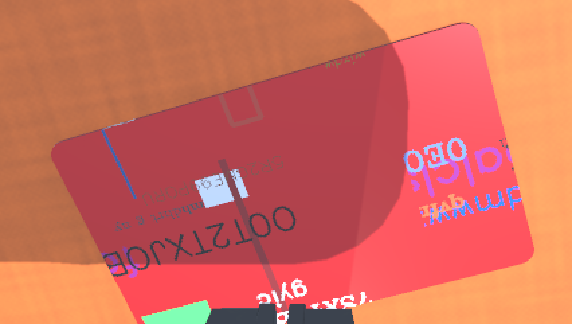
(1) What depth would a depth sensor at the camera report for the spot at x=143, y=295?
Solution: About 193 mm.
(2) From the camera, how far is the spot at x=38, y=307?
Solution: About 198 mm.
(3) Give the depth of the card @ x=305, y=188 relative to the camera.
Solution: About 179 mm.
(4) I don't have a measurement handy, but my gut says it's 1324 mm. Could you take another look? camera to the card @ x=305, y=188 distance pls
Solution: About 179 mm.
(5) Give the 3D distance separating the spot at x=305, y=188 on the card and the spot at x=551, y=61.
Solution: About 53 mm.
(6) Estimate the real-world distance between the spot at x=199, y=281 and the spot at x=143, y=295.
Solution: About 13 mm.
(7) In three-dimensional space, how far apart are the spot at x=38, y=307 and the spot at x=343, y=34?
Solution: About 90 mm.
